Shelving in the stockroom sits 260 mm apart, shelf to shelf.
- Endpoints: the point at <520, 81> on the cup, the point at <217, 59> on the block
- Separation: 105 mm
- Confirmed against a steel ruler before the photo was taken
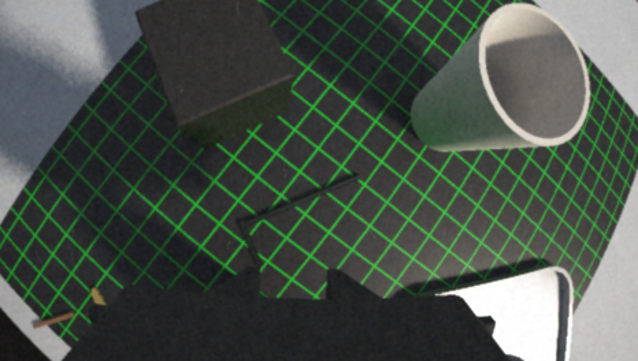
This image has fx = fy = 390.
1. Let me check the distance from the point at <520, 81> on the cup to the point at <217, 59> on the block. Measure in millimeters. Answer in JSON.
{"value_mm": 105}
